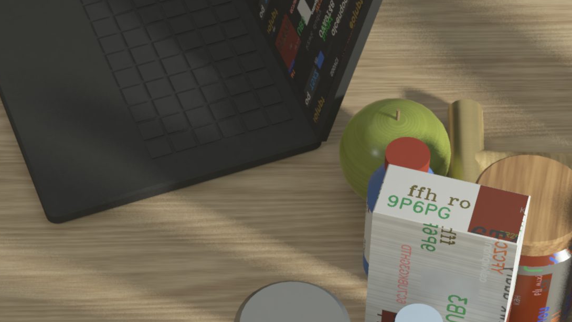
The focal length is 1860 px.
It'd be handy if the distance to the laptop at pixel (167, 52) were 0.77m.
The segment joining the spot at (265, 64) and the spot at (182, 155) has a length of 0.11m.
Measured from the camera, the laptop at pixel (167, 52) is 1.44m away.
